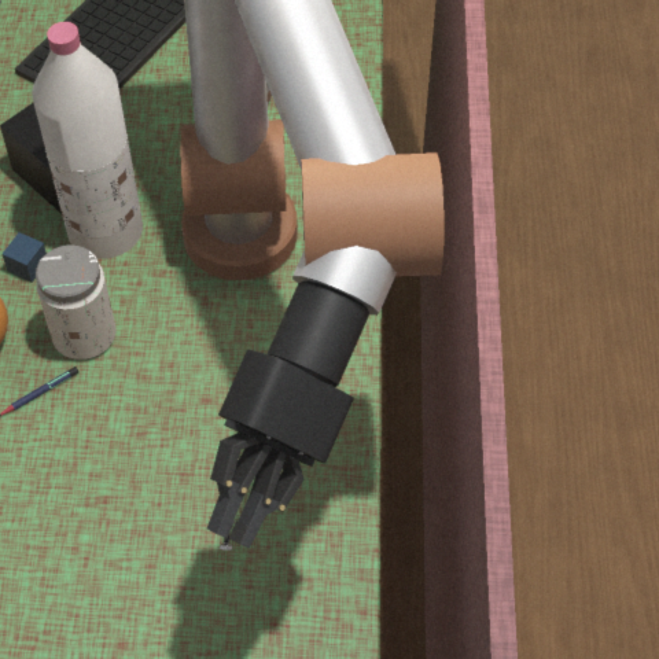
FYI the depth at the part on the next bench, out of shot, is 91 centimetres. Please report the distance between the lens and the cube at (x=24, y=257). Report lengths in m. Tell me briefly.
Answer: Close to 1.54 m.
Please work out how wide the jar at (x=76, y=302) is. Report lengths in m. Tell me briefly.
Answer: 0.07 m wide.
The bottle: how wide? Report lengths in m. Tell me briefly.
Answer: Something like 0.08 m.
